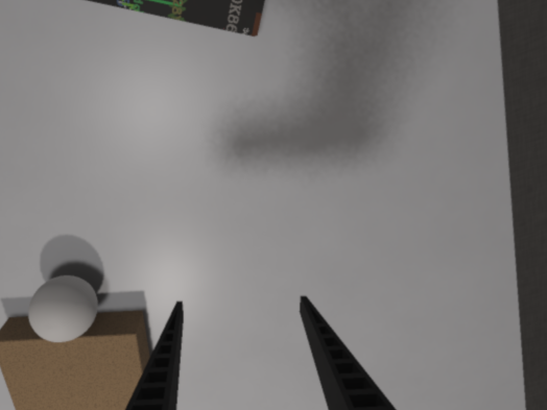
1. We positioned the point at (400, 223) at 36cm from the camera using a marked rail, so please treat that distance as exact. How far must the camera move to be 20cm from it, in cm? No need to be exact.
16cm
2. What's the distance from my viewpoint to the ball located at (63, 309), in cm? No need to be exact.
29cm
